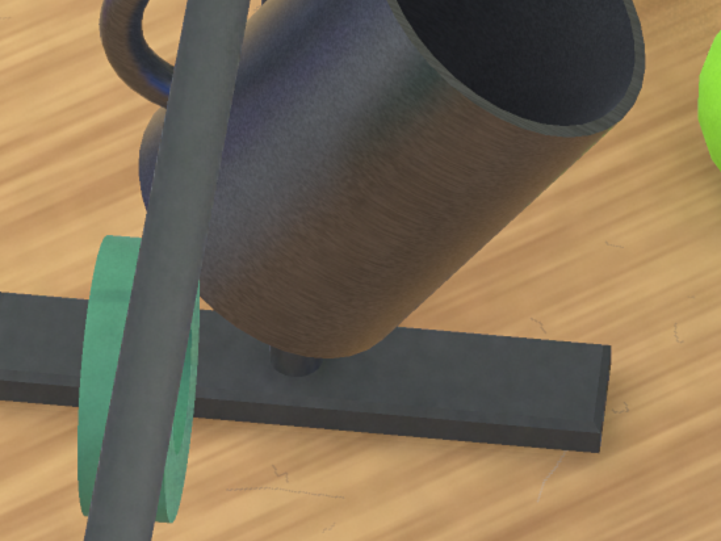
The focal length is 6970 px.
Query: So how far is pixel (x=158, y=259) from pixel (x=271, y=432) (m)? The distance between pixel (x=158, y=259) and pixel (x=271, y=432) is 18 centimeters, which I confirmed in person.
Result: 0.18
